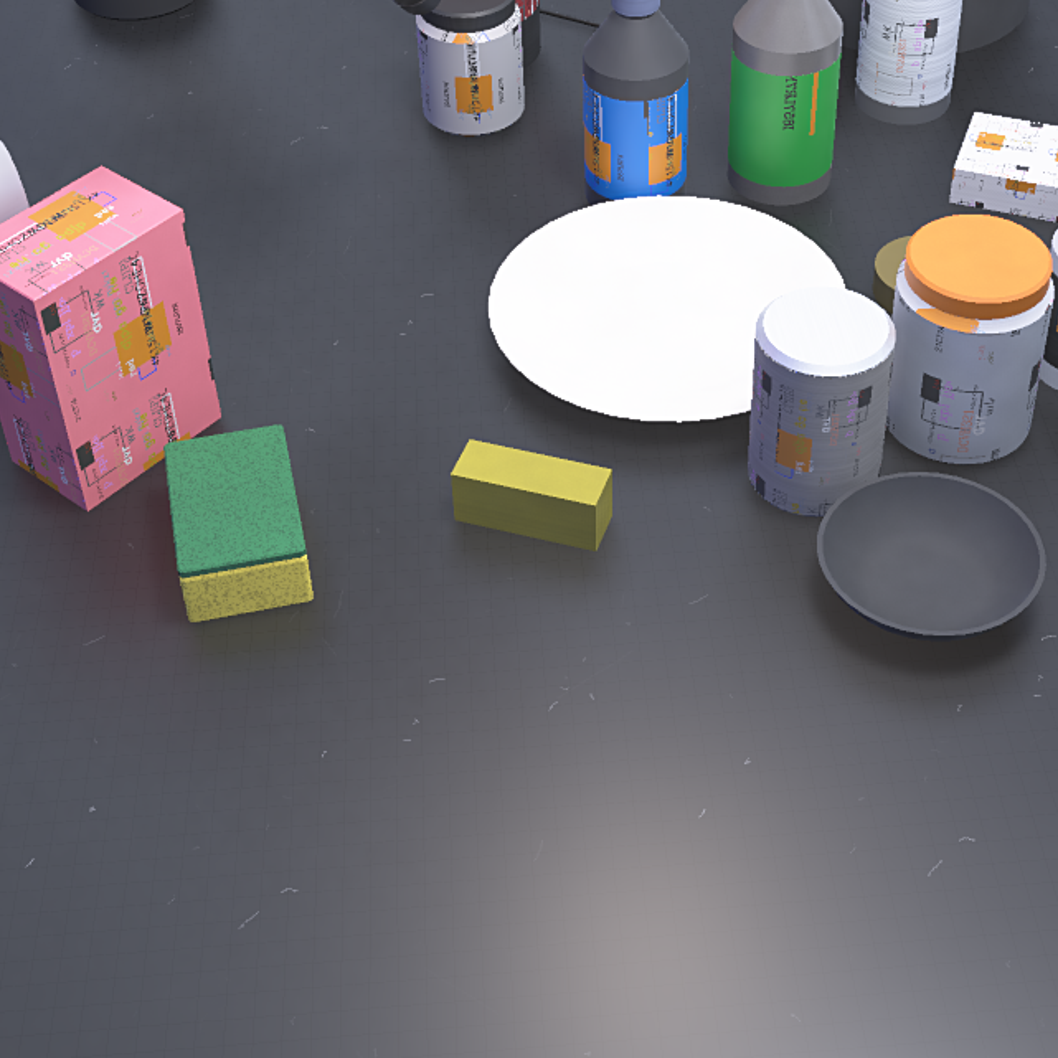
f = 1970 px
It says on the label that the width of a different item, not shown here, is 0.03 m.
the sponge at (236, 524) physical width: 0.06 m
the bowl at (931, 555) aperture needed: 0.12 m
